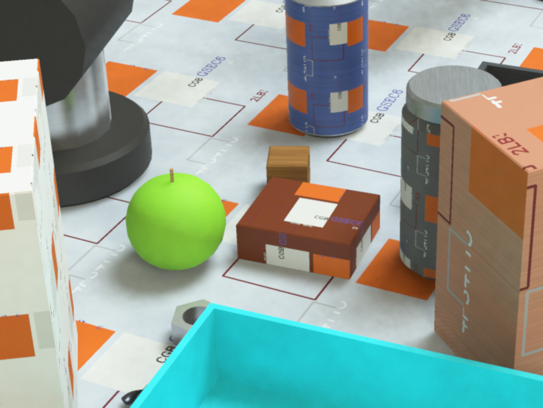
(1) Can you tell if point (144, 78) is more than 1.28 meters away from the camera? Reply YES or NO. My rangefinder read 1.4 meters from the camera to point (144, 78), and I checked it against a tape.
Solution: YES
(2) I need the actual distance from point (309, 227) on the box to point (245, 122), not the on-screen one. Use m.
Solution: I get 0.26 meters.
